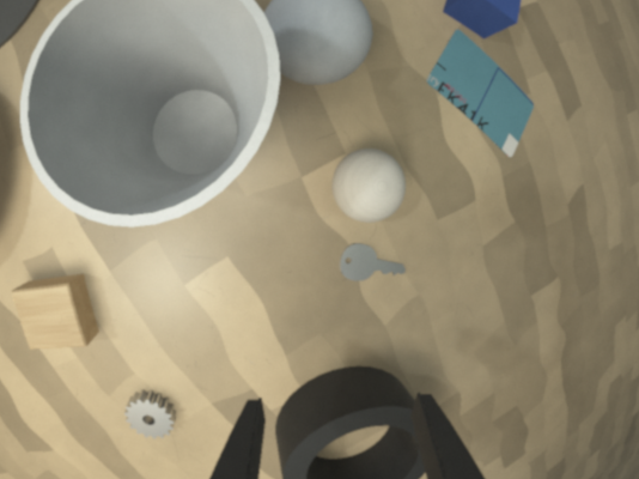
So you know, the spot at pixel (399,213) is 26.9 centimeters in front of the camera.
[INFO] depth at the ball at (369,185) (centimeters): 20.8
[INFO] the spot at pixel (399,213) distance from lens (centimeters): 26.9
